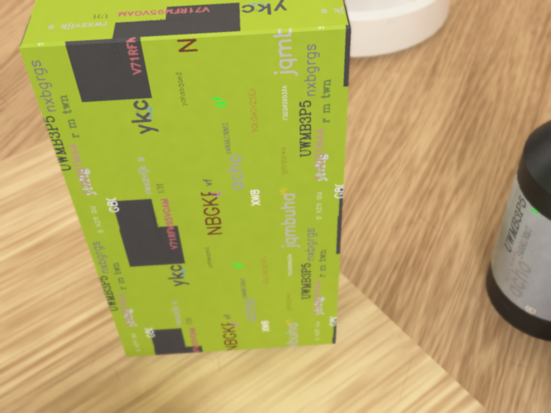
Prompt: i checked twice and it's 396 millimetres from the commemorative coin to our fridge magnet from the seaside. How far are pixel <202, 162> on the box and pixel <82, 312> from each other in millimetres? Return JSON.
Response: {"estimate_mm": 139}

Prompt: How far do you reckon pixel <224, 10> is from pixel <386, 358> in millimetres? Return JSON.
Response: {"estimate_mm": 176}

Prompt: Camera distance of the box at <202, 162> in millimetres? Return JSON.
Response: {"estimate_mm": 235}

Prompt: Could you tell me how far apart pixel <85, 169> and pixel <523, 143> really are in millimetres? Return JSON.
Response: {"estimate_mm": 272}

